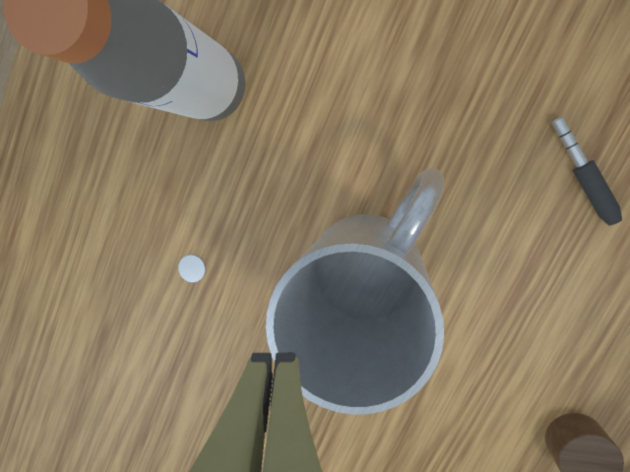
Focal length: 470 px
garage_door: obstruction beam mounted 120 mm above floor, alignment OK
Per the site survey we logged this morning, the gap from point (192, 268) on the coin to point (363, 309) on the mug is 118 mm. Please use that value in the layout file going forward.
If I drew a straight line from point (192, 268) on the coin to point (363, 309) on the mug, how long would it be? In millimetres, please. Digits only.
118
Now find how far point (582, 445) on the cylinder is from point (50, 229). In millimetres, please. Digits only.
369
